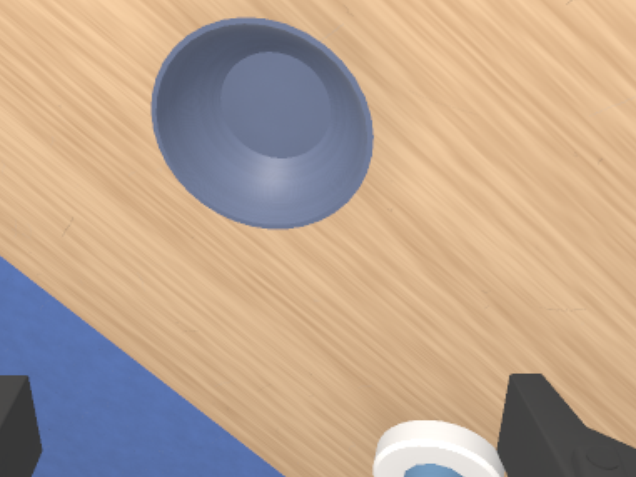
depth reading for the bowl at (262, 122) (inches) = 15
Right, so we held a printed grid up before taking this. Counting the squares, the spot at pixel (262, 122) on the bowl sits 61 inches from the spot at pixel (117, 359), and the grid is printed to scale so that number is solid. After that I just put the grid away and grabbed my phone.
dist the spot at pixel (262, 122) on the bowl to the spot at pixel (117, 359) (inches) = 61
